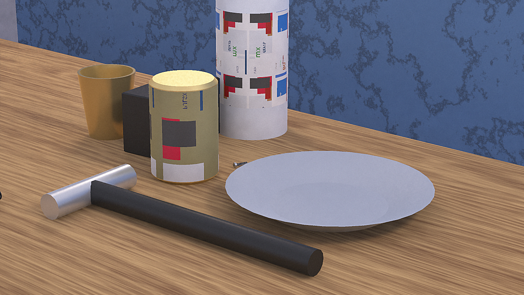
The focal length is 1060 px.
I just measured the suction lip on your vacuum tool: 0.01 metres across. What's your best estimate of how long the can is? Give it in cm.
12.5

